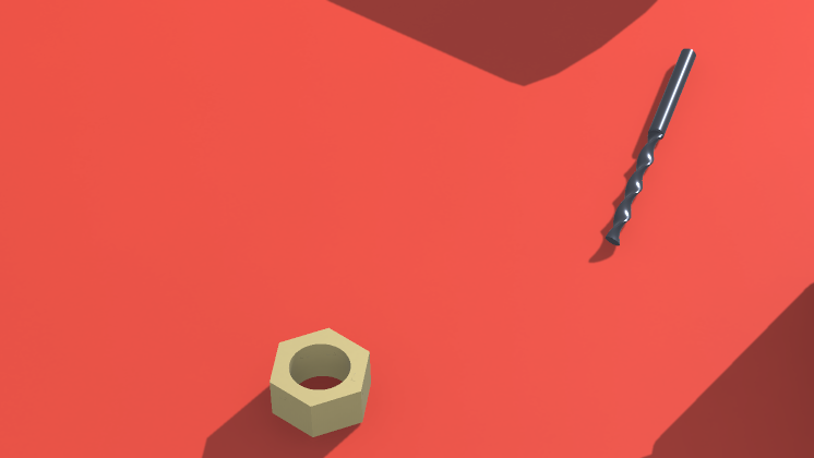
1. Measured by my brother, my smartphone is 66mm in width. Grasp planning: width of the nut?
17mm
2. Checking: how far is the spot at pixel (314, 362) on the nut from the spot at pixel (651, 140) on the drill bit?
84mm
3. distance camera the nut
561mm
